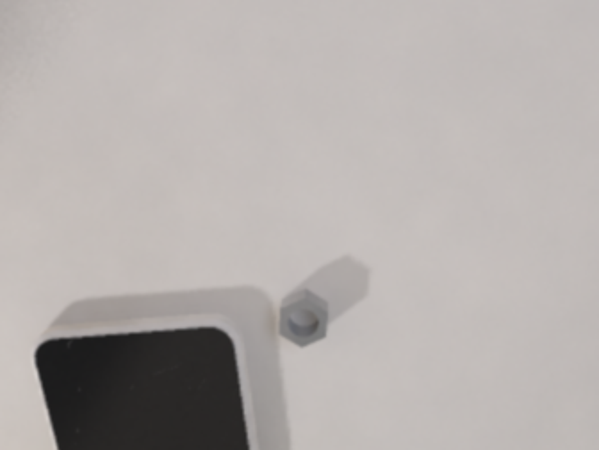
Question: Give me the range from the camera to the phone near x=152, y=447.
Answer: approximately 22.2 centimeters

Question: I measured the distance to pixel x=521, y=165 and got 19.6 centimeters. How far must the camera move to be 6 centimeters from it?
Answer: 13.6 centimeters

